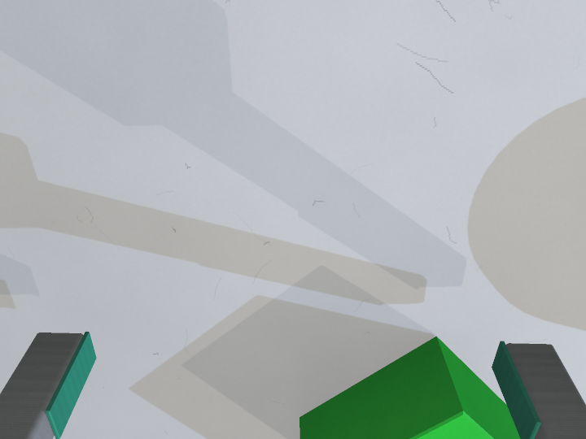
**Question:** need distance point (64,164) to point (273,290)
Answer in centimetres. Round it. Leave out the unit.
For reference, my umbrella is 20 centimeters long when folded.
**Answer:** 6

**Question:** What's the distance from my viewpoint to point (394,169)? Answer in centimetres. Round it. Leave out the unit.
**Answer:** 12

